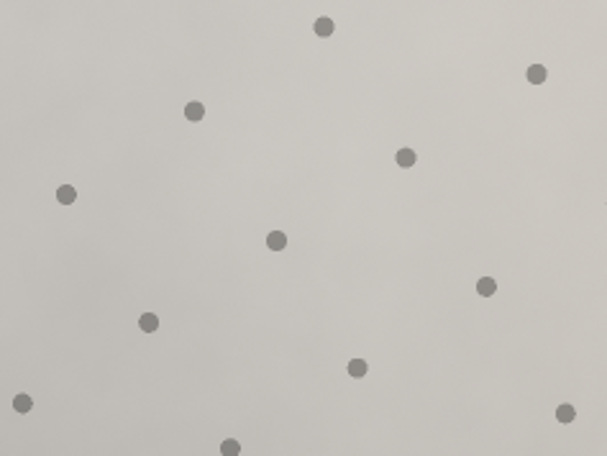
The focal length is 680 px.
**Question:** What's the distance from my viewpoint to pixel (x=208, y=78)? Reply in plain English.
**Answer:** 22.2 centimeters from the camera.

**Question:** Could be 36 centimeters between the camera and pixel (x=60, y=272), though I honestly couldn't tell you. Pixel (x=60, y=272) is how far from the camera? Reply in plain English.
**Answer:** The camera is 21.2 centimeters from pixel (x=60, y=272).

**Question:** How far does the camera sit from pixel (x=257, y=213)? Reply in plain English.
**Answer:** That's 22.2 centimeters.

